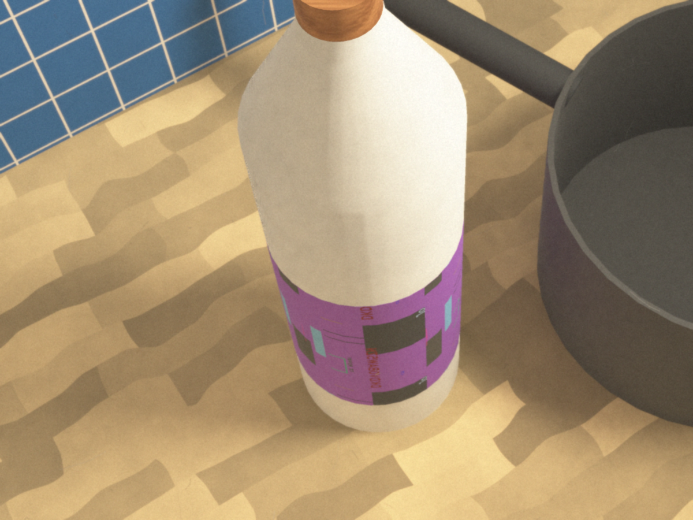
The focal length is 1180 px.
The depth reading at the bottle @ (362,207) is 43 centimetres.
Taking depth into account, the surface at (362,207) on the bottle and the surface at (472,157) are 30 centimetres apart.
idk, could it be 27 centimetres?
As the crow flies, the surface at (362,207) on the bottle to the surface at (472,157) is 30 centimetres.
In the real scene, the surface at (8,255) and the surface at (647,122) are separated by 39 centimetres, point to point.
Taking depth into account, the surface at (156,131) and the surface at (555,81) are 27 centimetres apart.
